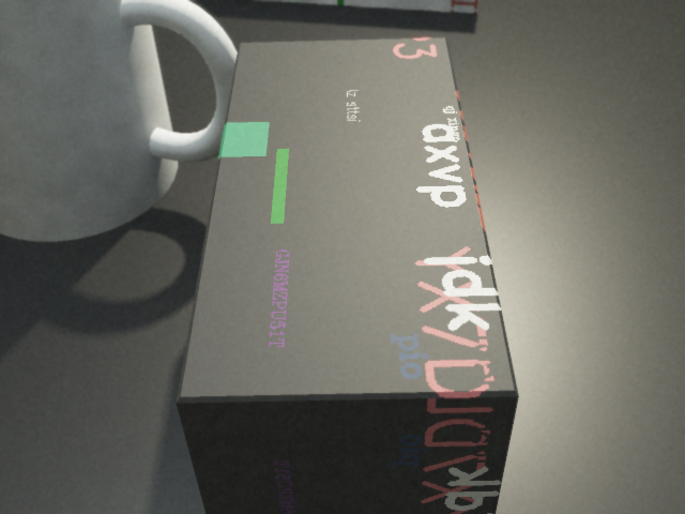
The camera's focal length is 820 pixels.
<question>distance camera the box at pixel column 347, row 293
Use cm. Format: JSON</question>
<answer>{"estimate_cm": 16.4}</answer>
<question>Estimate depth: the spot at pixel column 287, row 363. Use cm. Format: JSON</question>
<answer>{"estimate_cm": 15.2}</answer>
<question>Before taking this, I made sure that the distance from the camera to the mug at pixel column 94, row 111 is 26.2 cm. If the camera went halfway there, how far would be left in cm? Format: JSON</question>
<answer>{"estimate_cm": 13.1}</answer>
